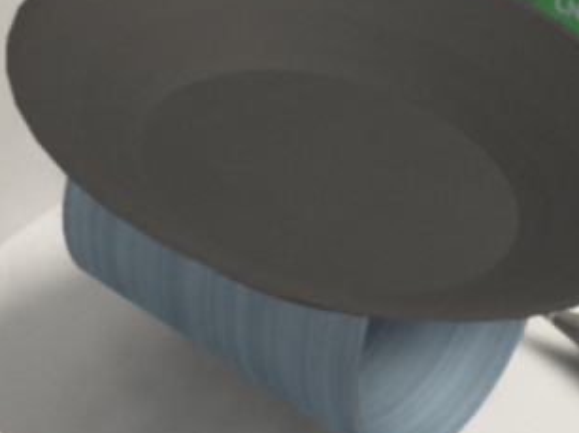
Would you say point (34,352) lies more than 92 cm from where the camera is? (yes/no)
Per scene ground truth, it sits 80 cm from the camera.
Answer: No
